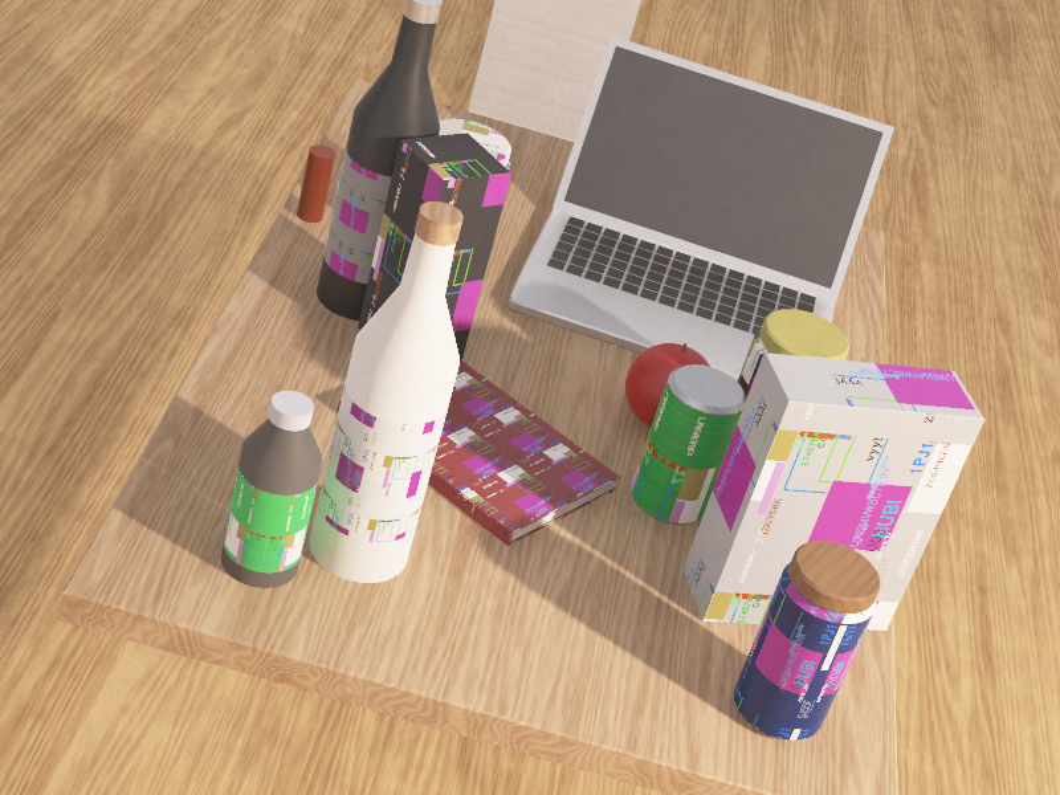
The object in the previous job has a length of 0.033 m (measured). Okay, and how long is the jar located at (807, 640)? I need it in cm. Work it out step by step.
Distance ~ 135.4 cm
Opposite edges: (768, 735), (846, 548)
Span in pixels = sqrt((846 - 768)**2 + (735 - 548)**2) = 203 px
Focal length ~ 1880 px
Actual span = distance * span in pixels / focal length = 135.4 * 203 / 1880 = 14.6 cm
